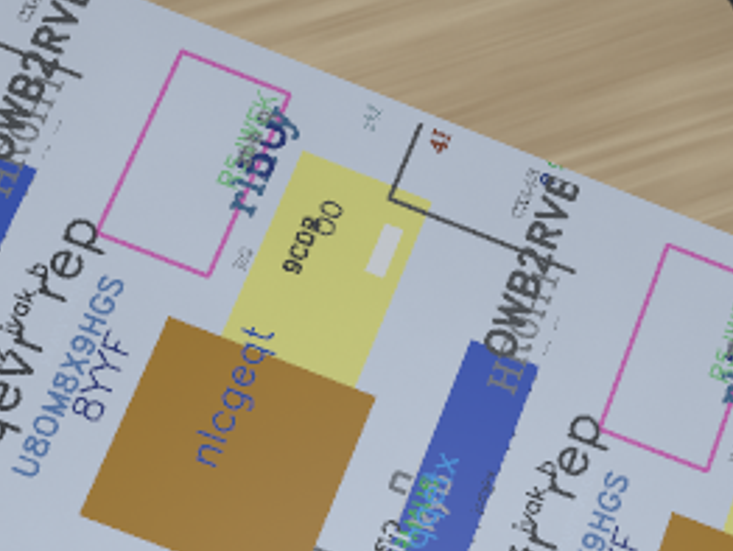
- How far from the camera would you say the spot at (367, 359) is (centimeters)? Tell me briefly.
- Roughly 27.2 centimetres from the viewpoint.
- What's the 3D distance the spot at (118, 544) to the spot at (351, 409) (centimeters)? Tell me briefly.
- I'd say 4.9 centimetres.
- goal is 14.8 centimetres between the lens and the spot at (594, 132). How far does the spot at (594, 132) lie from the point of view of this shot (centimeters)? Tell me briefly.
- 28.4 centimetres or so.
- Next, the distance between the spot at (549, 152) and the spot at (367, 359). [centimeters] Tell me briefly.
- Somewhere around 5.6 centimetres.
